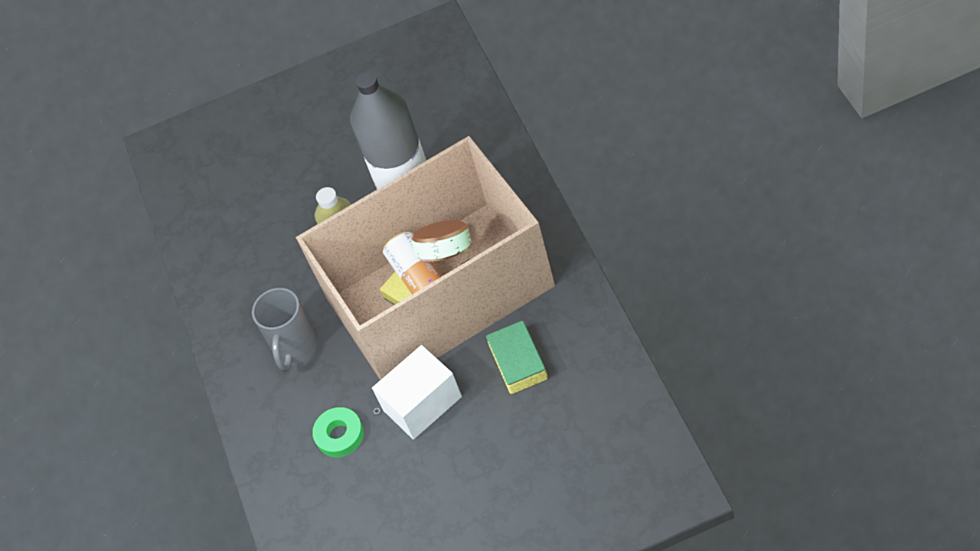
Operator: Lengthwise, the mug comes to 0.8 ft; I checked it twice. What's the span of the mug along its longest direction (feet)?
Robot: 0.8 ft
